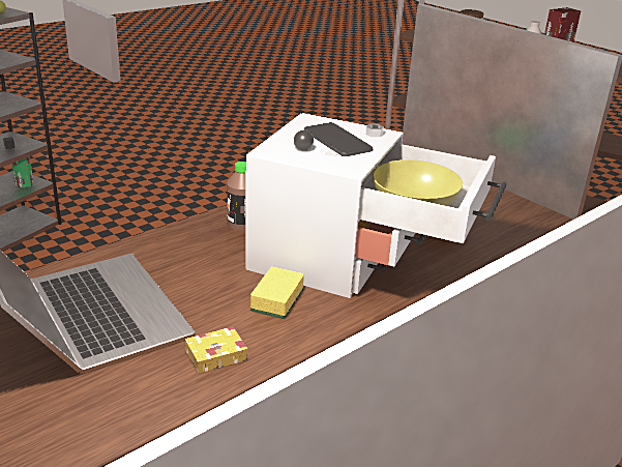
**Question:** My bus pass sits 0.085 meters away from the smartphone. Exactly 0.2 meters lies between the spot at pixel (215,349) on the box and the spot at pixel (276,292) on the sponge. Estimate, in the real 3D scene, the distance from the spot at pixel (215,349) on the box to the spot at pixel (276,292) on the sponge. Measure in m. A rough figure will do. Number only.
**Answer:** 0.2

